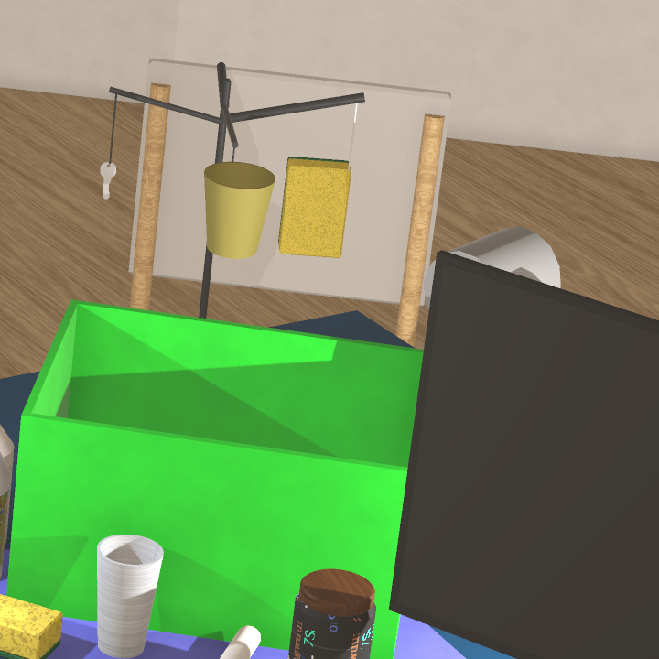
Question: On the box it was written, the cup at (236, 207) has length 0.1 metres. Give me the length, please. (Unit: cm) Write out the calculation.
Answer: Actual size = 10.0 cm (from the question)
So the length is 10.0 cm.
